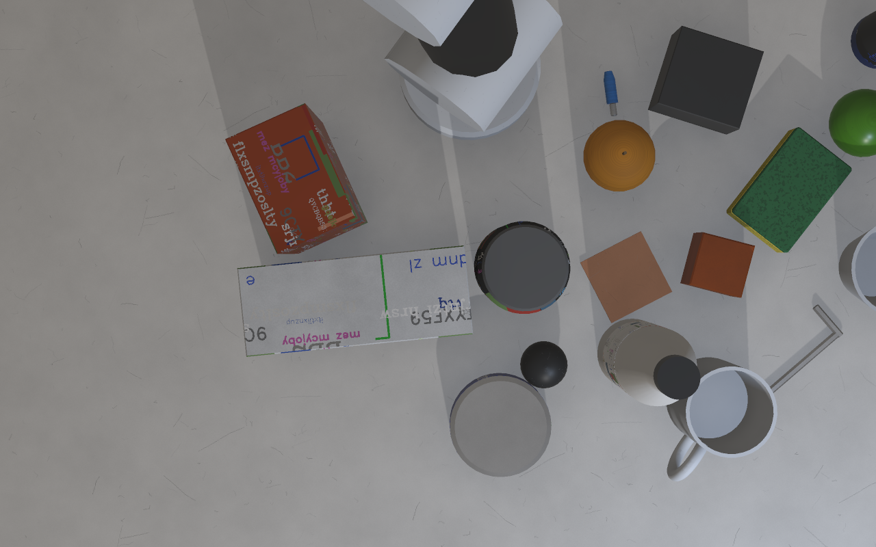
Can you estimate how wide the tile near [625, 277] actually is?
Approximately 58 mm.
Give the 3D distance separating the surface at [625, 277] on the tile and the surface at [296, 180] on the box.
Somewhere around 318 mm.
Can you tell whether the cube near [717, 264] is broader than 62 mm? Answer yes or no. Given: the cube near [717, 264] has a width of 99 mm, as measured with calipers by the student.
Yes
